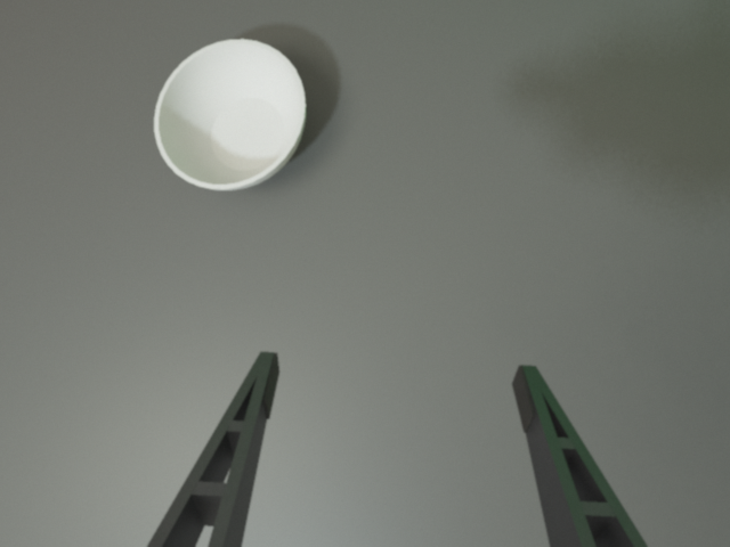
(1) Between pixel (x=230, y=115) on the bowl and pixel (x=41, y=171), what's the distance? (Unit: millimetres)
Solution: 167
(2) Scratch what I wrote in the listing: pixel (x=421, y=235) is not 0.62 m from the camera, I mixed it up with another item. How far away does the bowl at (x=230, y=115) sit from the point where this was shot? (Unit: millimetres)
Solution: 363
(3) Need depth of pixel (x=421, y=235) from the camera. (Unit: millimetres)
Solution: 330
